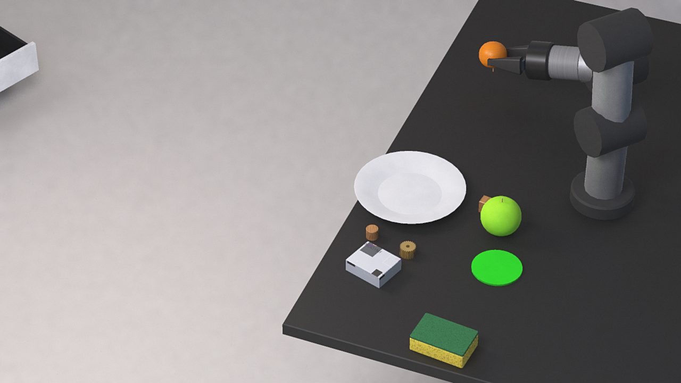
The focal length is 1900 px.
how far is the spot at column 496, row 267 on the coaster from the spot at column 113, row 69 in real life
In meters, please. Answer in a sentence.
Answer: The distance from the spot at column 496, row 267 on the coaster to the spot at column 113, row 69 is 1.85 metres.
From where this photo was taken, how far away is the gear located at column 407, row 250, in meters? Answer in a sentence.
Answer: The depth of the gear located at column 407, row 250 is 3.81 metres.
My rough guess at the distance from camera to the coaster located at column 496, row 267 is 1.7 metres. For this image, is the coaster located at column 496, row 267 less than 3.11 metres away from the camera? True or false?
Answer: false
